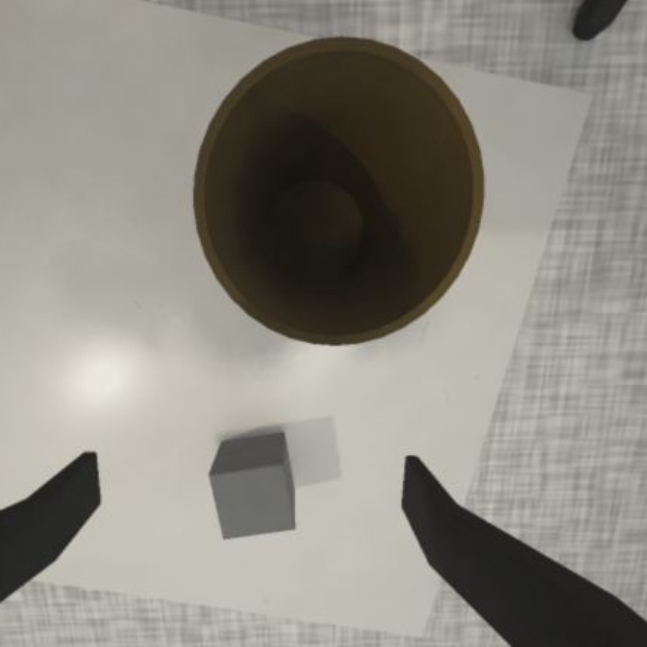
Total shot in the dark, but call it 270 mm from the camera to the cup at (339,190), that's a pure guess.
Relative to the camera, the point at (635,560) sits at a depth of 268 mm.
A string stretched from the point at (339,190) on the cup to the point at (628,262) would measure 166 mm.
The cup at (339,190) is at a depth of 209 mm.
